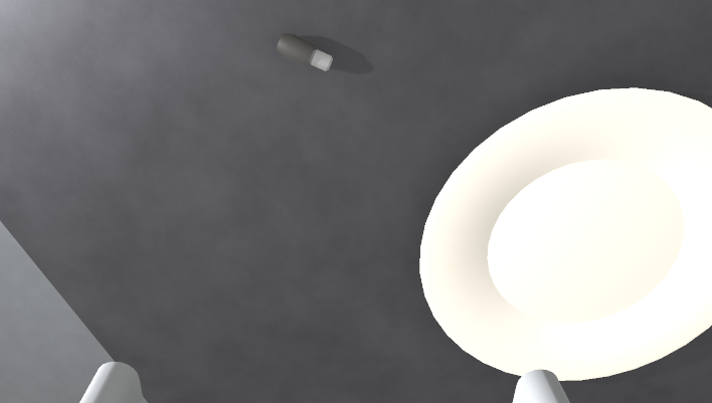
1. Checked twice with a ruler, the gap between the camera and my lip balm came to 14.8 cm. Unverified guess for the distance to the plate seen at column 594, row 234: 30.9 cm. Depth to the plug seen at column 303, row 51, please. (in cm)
34.4 cm
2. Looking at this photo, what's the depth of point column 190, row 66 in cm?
36.4 cm
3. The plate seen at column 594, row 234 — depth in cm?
41.7 cm
